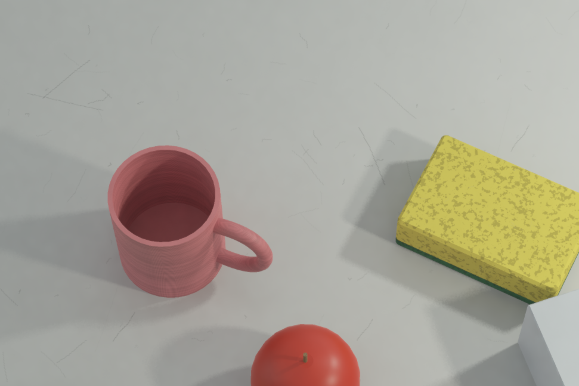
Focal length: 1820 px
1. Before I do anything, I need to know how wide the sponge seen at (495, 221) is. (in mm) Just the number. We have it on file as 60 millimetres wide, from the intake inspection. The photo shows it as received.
60
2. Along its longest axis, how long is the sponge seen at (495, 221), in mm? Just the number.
86
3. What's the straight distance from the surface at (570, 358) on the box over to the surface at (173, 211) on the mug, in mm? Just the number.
217
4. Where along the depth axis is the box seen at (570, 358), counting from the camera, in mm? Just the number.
840
